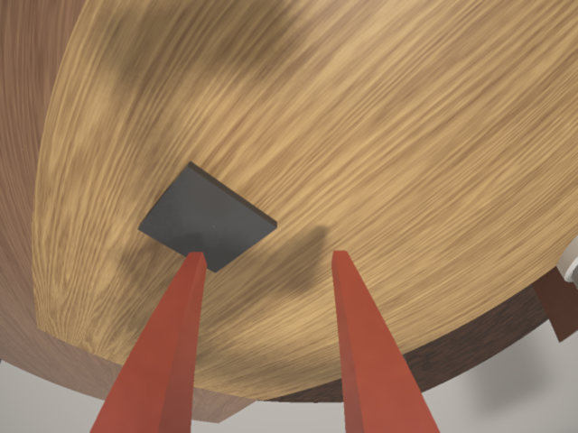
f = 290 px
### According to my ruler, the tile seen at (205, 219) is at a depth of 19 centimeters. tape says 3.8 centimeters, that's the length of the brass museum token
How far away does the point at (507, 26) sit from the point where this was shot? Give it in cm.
10.7

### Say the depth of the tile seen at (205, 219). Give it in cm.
19

